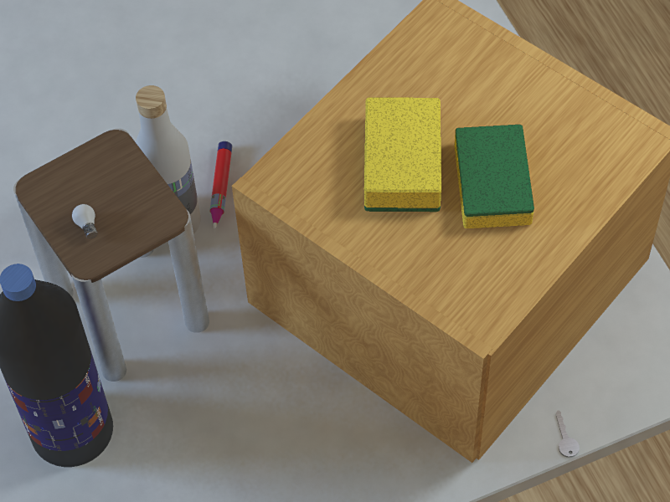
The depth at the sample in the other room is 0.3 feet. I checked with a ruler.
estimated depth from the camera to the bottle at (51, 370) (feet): 5
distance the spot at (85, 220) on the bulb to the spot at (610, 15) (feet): 5.5
